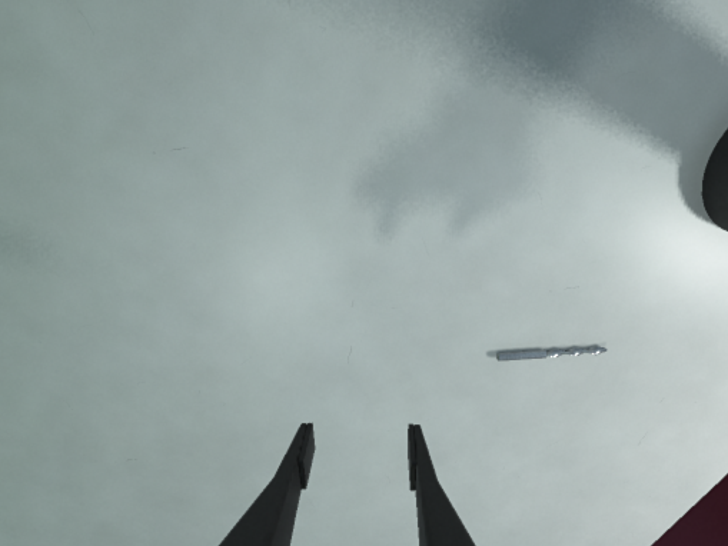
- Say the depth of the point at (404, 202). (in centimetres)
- 22.1 cm
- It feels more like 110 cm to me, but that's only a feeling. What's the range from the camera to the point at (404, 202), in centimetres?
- 22.1 cm
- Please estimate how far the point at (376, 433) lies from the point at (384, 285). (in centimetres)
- 13.6 cm
